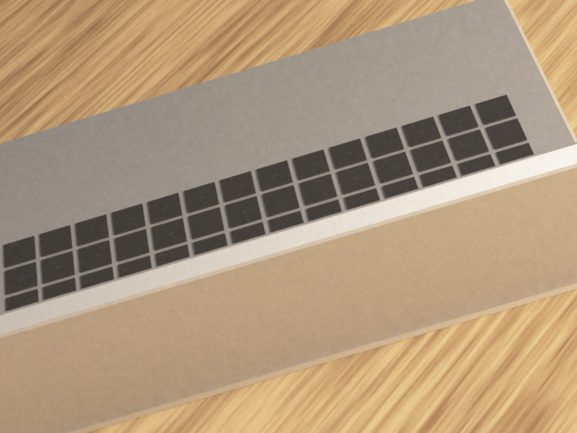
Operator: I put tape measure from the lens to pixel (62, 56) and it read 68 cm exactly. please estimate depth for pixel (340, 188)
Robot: The depth is 56 cm.
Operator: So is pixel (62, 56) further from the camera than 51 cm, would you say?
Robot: Yes.
